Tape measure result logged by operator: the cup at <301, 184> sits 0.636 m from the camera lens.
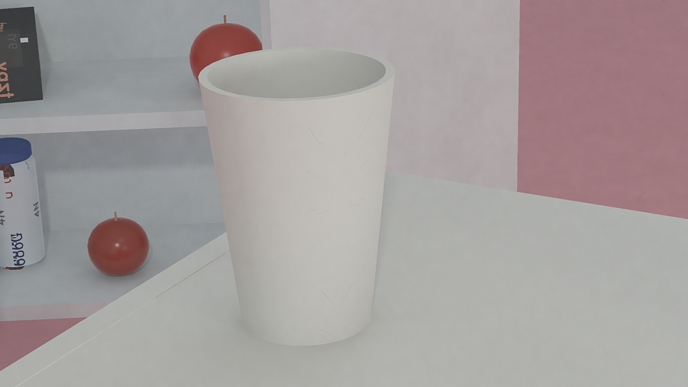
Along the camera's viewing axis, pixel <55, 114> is 2.002 m out.
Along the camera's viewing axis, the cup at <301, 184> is 0.636 m out.
